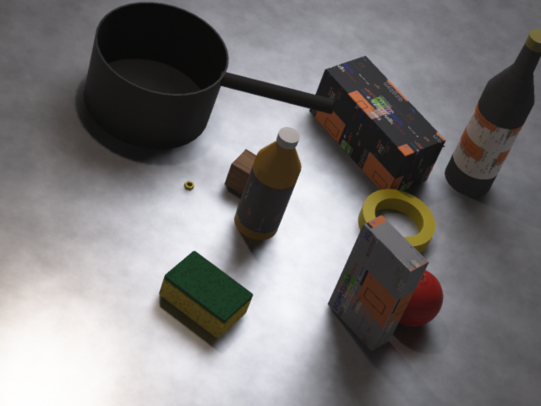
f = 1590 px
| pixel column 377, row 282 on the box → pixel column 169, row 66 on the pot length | 0.56m |
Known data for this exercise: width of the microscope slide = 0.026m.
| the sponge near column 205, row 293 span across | 0.08m |
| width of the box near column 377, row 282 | 0.1m |
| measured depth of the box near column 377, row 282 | 2.13m |
